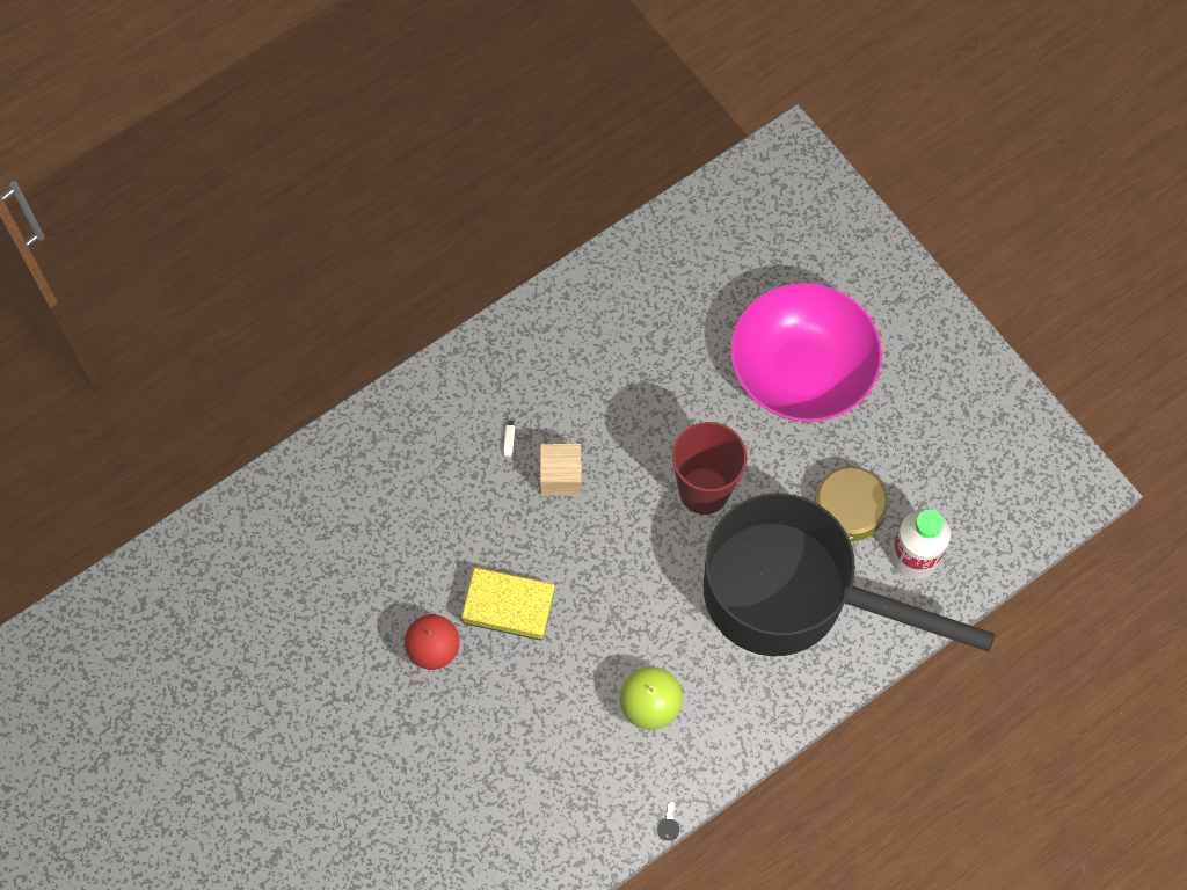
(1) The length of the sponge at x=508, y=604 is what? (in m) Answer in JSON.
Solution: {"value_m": 0.1}
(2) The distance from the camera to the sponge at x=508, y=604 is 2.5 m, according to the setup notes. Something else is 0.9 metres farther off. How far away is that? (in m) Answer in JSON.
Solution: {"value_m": 3.4}
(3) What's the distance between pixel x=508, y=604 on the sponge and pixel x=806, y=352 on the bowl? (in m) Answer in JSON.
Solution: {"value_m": 0.49}
